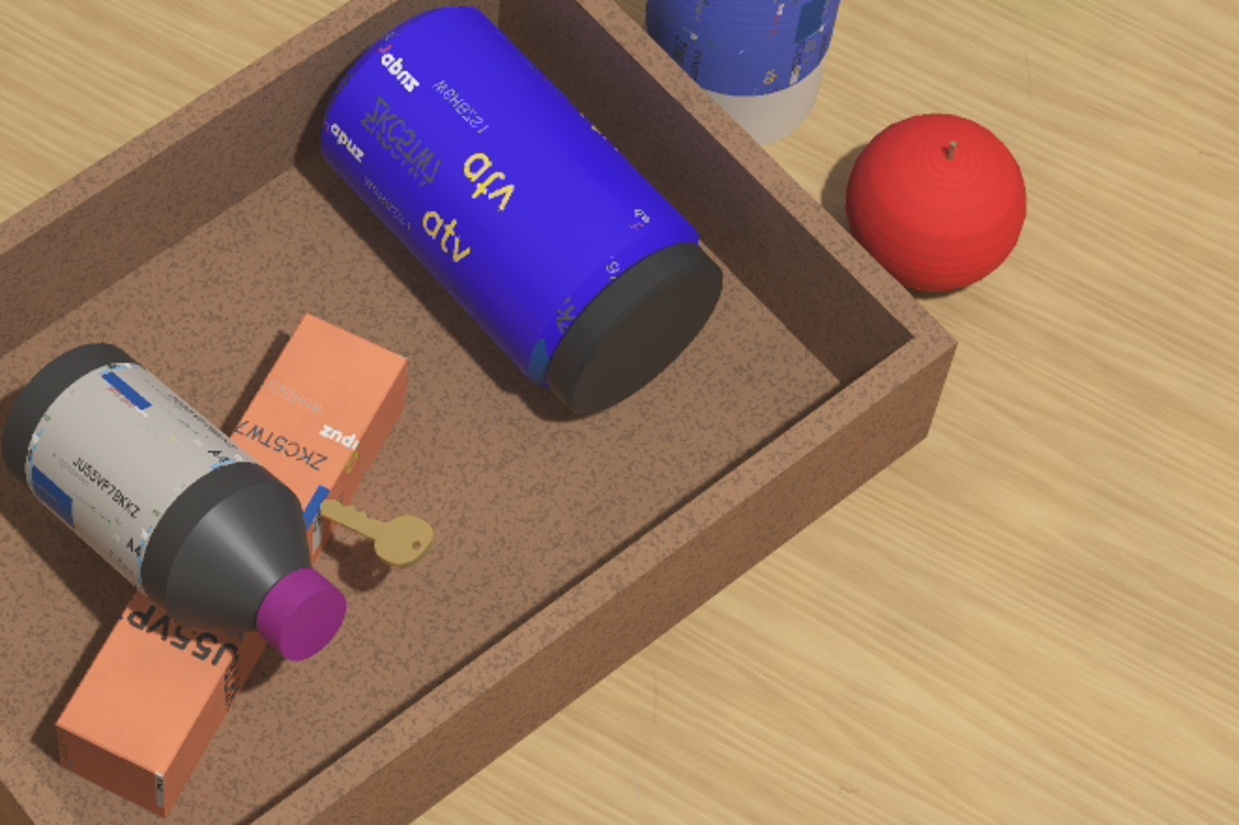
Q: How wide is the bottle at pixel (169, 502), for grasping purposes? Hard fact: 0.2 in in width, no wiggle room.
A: About 0.2 ft, going by the photo. Is 0.2 in a typo?
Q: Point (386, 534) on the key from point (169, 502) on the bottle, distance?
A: 0.3 ft
